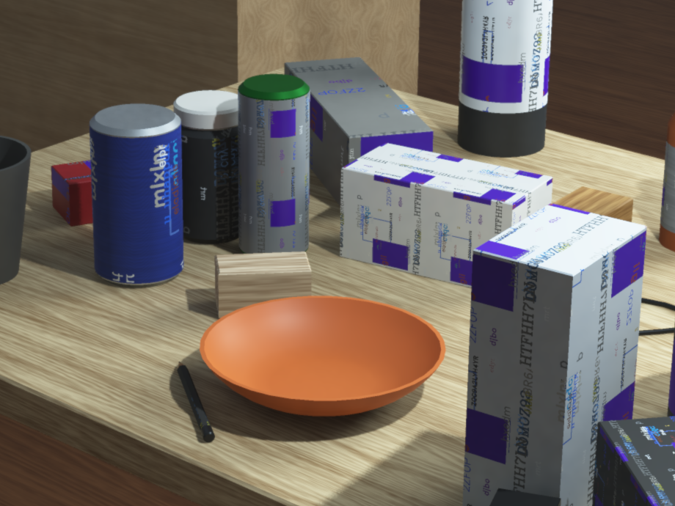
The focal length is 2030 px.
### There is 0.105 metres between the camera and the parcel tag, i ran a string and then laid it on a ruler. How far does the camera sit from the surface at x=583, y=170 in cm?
roughly 171.5 centimetres

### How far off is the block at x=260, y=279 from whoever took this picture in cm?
roughly 141.7 centimetres

